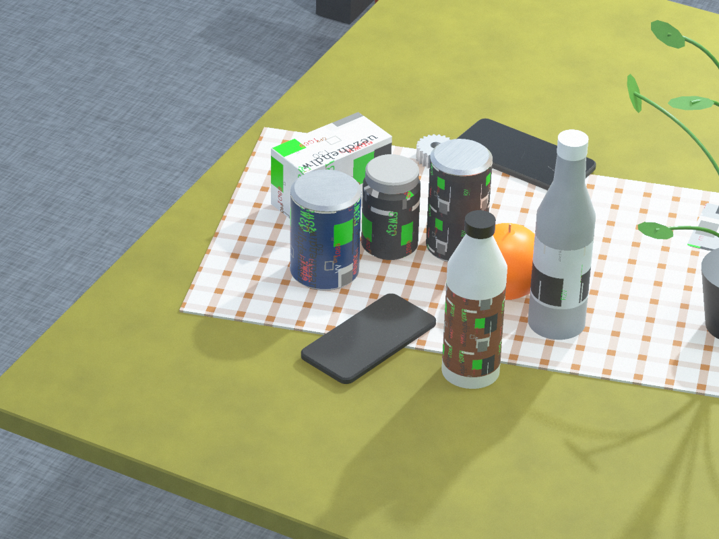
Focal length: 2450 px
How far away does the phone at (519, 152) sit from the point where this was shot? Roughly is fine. ~279 cm
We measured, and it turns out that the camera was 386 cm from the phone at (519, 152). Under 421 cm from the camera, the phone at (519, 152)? yes
